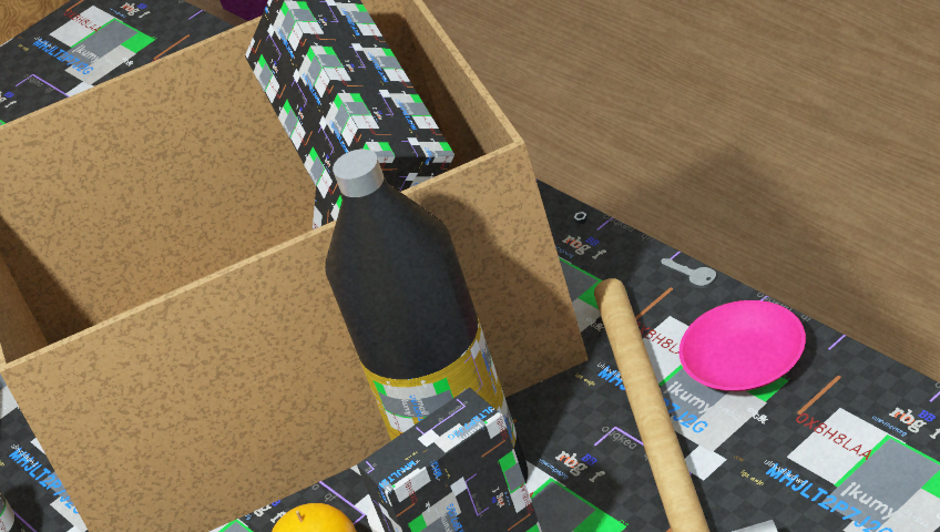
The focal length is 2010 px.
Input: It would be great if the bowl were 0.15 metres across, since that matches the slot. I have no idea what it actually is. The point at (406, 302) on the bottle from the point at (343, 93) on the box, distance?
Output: 0.22 metres
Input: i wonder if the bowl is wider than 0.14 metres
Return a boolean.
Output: false
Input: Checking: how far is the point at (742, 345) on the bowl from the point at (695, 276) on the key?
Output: 0.09 metres
